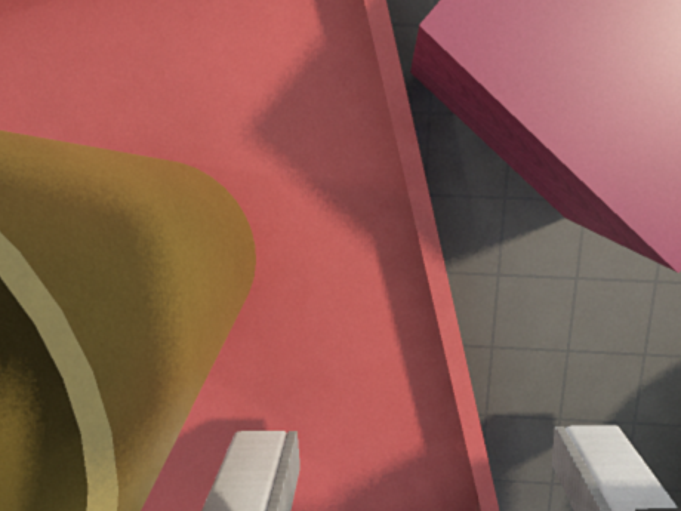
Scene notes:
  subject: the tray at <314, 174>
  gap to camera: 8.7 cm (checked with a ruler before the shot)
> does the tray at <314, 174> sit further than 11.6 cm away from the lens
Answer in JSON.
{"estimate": false}
